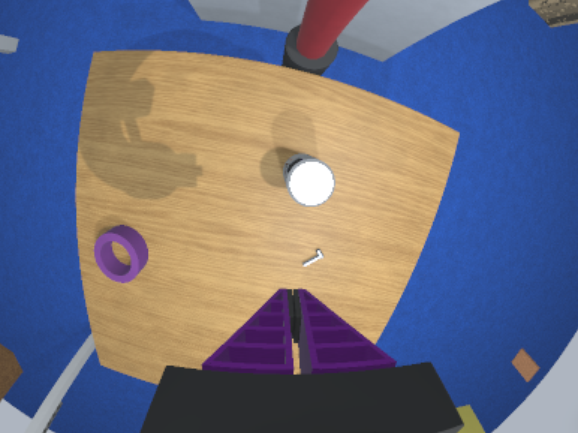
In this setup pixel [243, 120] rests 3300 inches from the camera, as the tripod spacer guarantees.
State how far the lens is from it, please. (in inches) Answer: About 17 inches, going by the photo. Is 3300 inches a typo?
